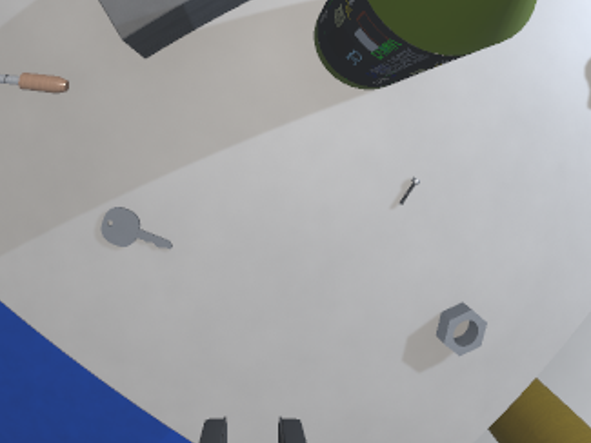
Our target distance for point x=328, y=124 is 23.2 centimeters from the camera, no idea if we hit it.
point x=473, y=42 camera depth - 15.2 centimeters.
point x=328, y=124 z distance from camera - 30.1 centimeters.
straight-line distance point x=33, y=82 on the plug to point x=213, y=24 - 12.5 centimeters.
